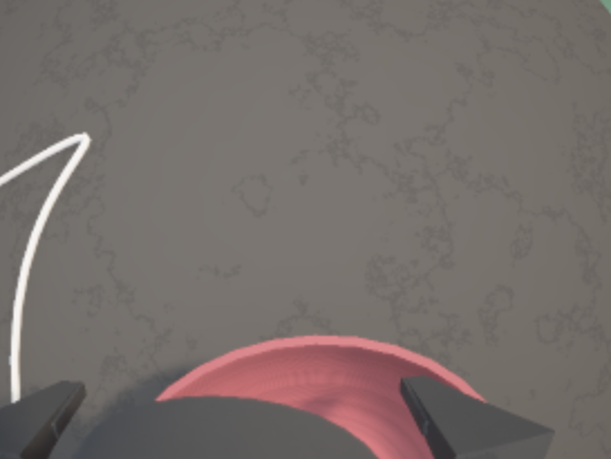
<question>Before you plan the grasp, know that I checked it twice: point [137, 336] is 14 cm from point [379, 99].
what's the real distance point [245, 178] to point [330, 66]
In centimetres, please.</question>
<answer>6.5 centimeters</answer>
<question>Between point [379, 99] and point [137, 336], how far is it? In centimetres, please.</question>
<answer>14 centimeters</answer>
